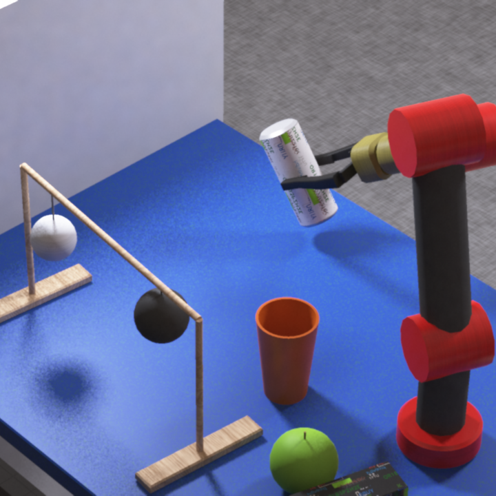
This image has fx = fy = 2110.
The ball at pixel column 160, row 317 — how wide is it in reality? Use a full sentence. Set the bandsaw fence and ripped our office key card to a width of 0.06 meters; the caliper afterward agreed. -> The ball at pixel column 160, row 317 measures 0.06 meters across.
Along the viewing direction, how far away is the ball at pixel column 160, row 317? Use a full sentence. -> The z-distance from the camera to the ball at pixel column 160, row 317 is 2.33 meters.
